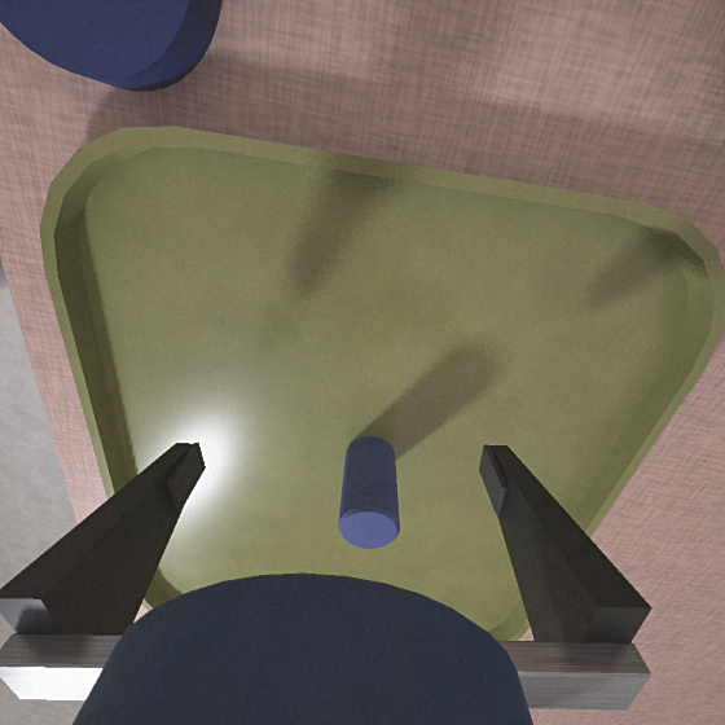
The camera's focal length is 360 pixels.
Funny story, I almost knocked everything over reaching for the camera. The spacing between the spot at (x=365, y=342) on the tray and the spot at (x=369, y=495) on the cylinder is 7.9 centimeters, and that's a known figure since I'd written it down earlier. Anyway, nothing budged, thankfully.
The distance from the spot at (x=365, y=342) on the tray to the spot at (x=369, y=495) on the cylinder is 7.9 centimeters.
